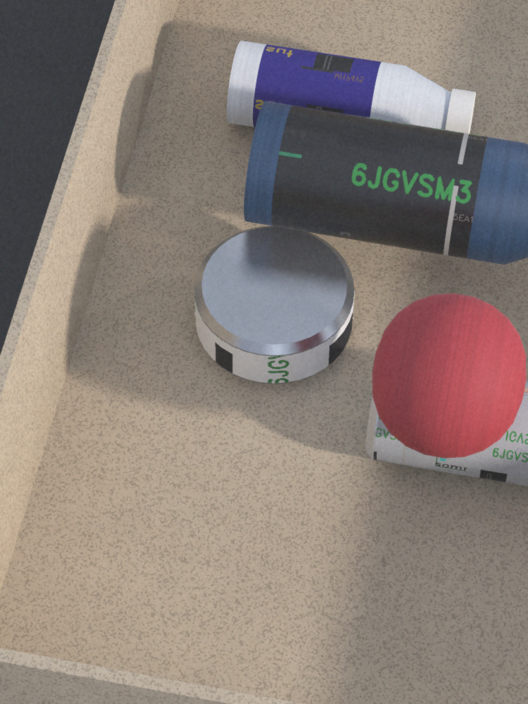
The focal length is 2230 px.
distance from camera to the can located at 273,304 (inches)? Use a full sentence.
The depth at the can located at 273,304 is 46.1 in.

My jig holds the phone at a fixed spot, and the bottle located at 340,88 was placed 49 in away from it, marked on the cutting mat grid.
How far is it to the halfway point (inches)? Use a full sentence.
That would be 24.5 in.

